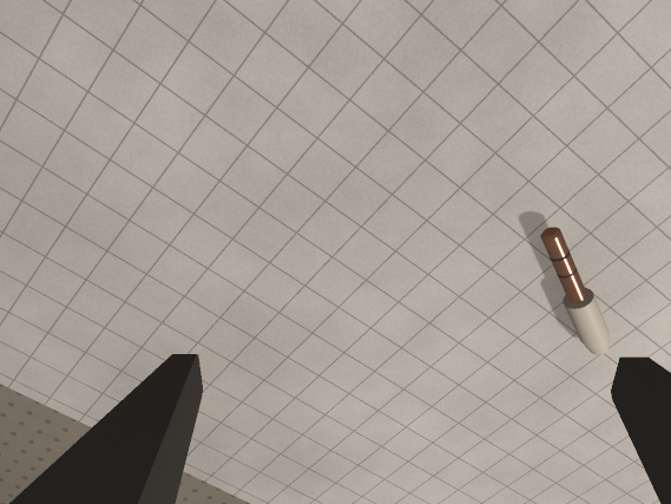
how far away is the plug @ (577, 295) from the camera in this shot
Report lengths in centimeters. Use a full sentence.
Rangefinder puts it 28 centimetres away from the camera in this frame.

The depth of the plug @ (577, 295) is 28 centimetres.

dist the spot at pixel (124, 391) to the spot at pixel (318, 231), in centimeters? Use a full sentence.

A string stretched from the spot at pixel (124, 391) to the spot at pixel (318, 231) would measure 13.9 centimetres.

